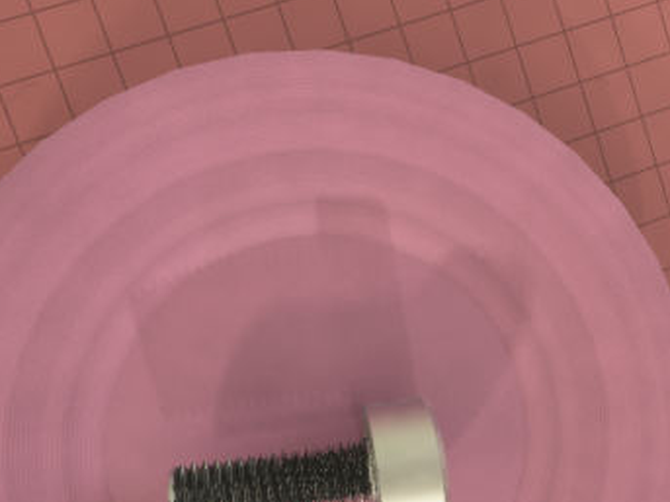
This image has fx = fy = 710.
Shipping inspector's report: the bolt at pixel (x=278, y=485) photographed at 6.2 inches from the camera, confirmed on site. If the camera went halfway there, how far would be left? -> 3.1 inches
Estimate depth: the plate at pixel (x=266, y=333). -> 7 inches
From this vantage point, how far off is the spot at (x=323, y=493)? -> 6.3 inches
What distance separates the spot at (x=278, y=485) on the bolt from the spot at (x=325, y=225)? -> 2.5 inches
